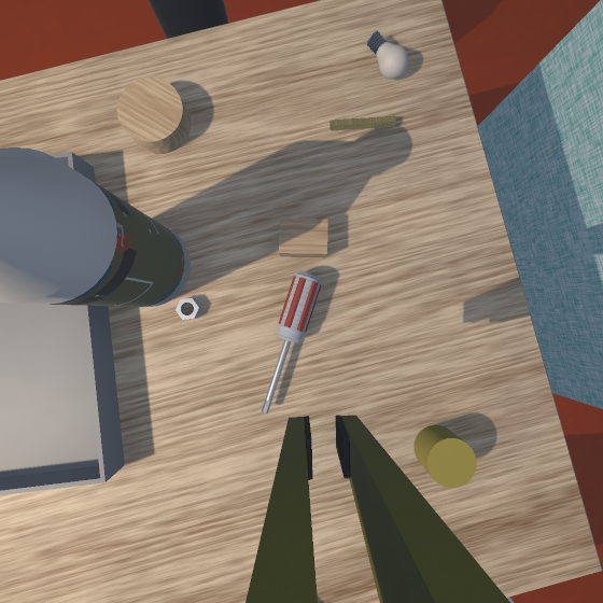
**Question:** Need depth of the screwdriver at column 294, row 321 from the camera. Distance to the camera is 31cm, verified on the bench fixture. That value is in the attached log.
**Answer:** 31cm

